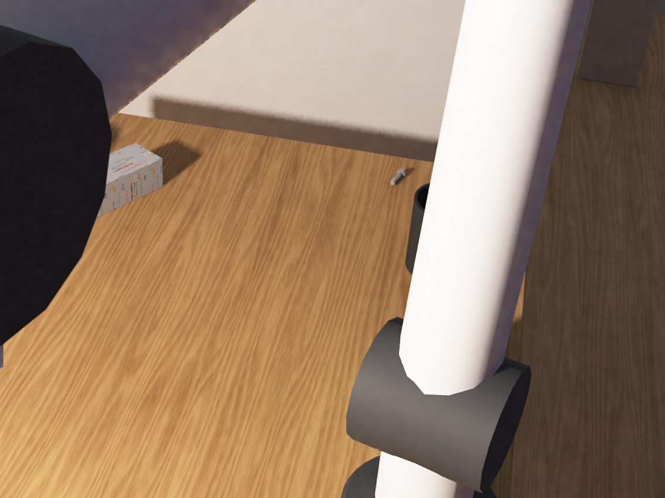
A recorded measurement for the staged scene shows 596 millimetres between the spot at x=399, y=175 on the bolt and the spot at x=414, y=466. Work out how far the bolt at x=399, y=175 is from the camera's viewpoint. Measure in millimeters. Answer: around 1447 millimetres
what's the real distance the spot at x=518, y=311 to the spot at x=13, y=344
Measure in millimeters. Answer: around 508 millimetres
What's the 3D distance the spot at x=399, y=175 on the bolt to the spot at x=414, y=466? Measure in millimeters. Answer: 596 millimetres
